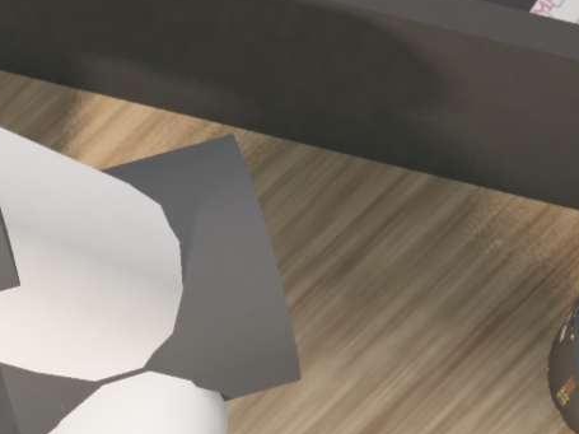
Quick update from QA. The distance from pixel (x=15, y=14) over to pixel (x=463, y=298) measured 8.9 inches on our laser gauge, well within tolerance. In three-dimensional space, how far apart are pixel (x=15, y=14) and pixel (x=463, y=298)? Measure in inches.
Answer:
8.9 inches
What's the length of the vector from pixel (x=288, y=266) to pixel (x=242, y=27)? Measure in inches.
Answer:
6.7 inches
